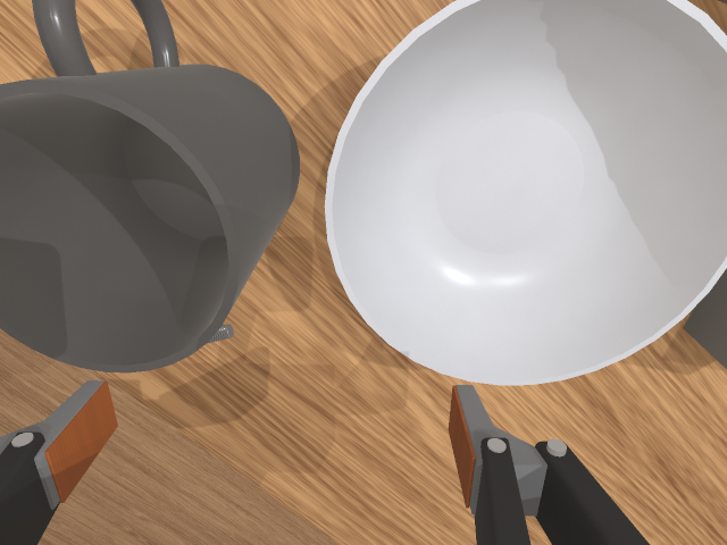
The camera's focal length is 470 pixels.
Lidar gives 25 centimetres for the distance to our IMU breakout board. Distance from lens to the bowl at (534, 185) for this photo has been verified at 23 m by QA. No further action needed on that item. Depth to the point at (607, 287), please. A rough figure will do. about 23 centimetres
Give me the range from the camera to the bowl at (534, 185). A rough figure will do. It looks closer to 23 centimetres, so I'd double-check that 23 m.
